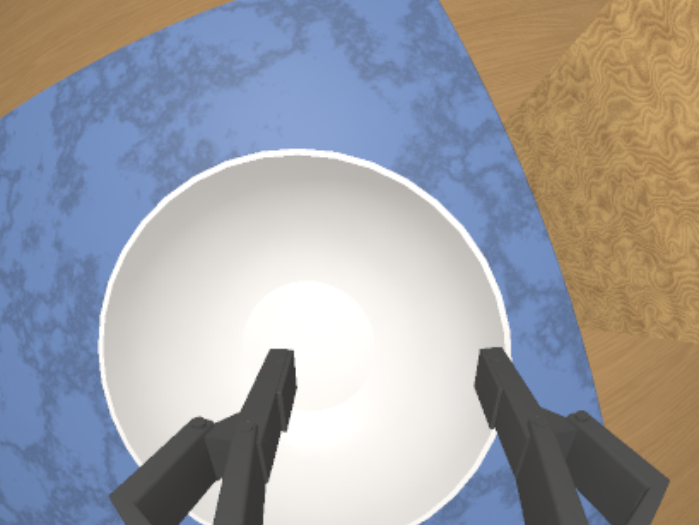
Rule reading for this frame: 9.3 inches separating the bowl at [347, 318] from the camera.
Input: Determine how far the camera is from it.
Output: 9.3 inches
